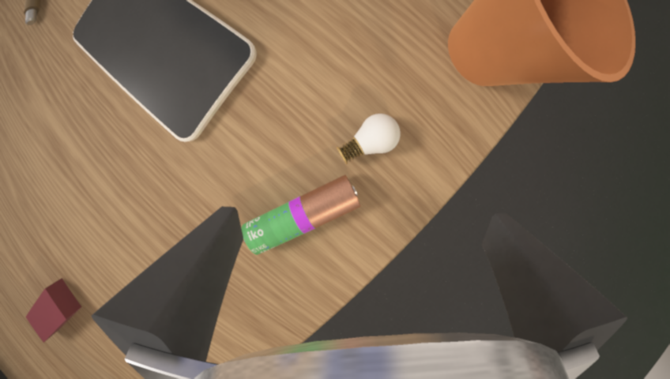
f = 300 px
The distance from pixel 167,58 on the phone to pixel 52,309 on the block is 24.6 centimetres.
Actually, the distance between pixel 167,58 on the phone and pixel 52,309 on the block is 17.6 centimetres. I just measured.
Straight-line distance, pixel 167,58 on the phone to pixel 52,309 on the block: 17.6 centimetres.
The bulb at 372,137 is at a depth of 11.5 centimetres.
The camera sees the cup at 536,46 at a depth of 6.3 centimetres.
